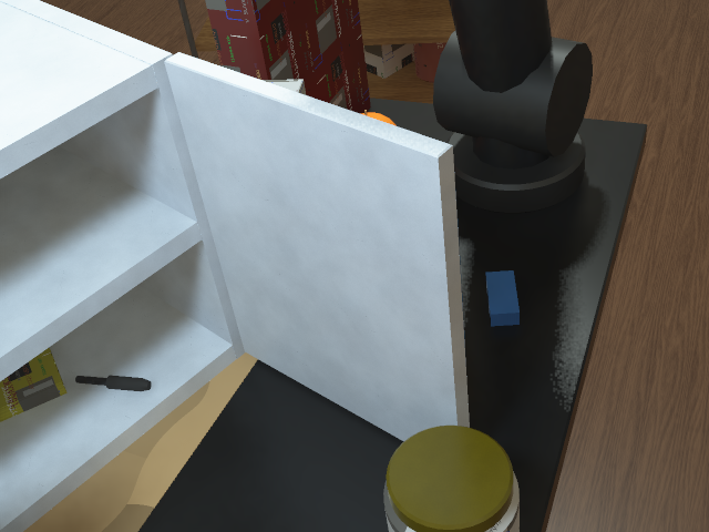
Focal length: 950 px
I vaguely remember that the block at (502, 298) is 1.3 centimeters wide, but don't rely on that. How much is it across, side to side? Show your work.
Distance ≈ 82.2 cm
Endpoints: (487, 299), (516, 296)
Apparent size = √((516 − 487)² + (299 − 296)²) = 29 px
Physical size = distance × apparent size / focal length = 82.2 × 29 / 950 = 2.5 cm
